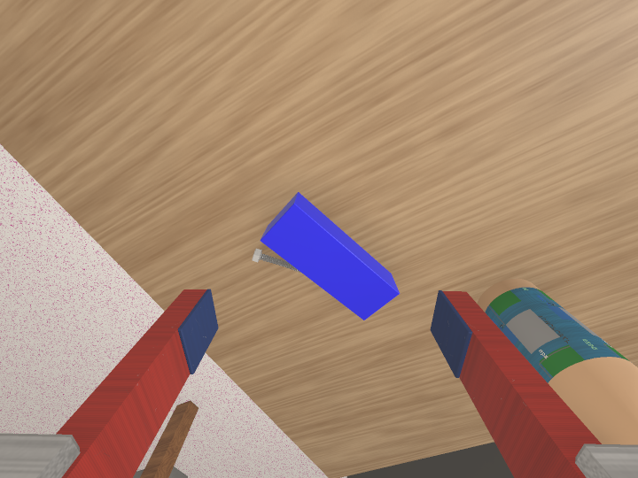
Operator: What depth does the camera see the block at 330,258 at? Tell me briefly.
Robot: About 21.8 centimeters.
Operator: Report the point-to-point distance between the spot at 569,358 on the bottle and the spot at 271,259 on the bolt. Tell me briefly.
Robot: Roughly 24.6 centimeters in a straight line.
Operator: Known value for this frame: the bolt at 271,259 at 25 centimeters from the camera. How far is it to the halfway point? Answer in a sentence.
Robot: Going by the figure you gave, it's 12.5 centimeters.
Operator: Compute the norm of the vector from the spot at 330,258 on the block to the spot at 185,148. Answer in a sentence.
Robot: It comes to 15.3 centimeters.
